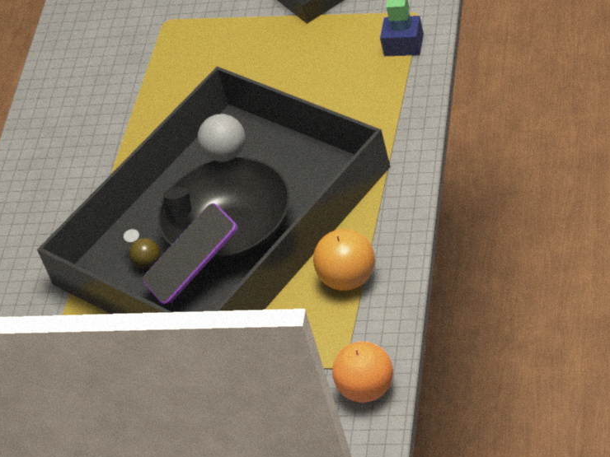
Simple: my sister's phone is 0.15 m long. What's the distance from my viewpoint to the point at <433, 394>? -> 3.25 m
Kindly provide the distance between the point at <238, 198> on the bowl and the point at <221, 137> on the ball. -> 0.1 m
